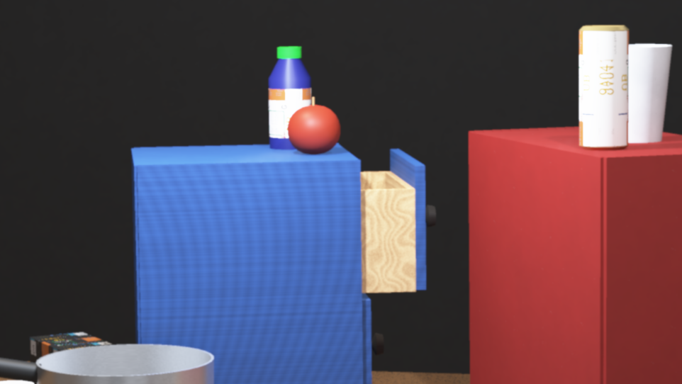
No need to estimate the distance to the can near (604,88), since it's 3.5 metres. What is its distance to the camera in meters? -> 3.5
